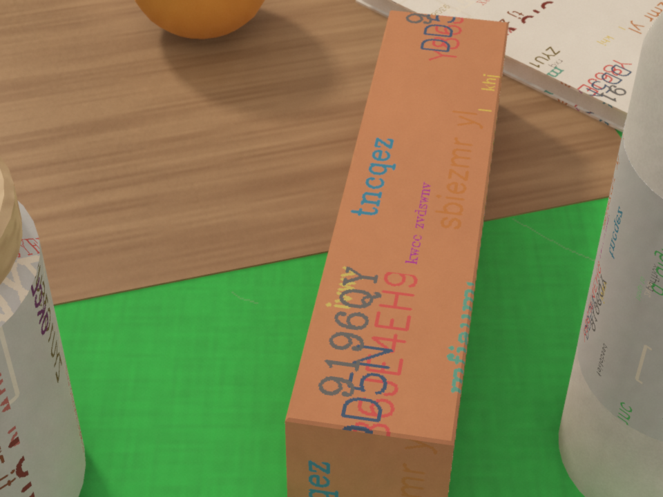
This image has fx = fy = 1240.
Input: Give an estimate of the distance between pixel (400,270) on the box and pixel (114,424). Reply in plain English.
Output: Between pixel (400,270) on the box and pixel (114,424), the distance is 9.8 cm.
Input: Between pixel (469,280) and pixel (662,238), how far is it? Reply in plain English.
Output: The straight-line distance between pixel (662,238) and pixel (469,280) is 9 cm.
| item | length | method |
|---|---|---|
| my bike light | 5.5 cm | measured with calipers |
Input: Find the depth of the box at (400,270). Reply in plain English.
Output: The range from the camera to the box at (400,270) is 36.7 cm.
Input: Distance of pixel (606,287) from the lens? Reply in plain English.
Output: Seen from the camera, pixel (606,287) lies at a depth of 31.2 cm.
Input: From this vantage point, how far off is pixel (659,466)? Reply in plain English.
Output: The distance between the lens and pixel (659,466) is 32.8 cm.
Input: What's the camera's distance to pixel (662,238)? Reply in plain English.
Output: The distance from the camera to pixel (662,238) is 28.2 cm.
